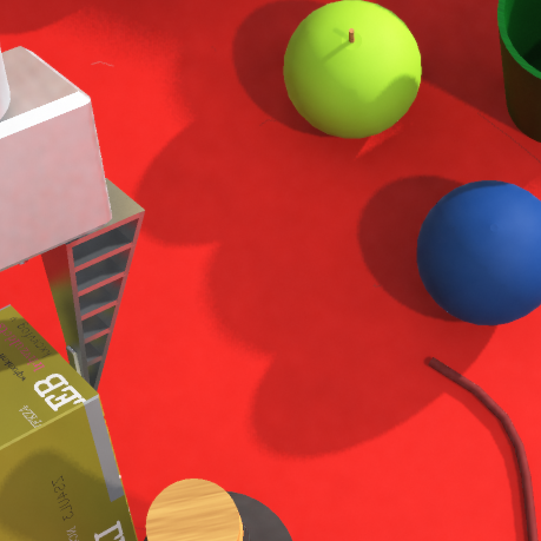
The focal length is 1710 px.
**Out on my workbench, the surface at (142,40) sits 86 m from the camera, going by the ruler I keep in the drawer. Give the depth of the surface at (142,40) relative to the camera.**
About 86.4 centimetres, going by the photo. Is 86 m a typo?

